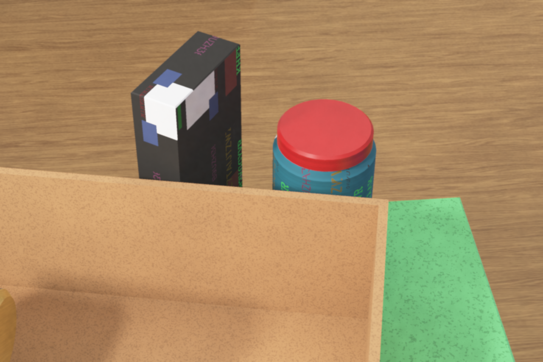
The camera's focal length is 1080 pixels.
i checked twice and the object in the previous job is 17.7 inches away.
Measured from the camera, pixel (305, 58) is 84.7 inches away.
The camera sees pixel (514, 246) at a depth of 69.1 inches.
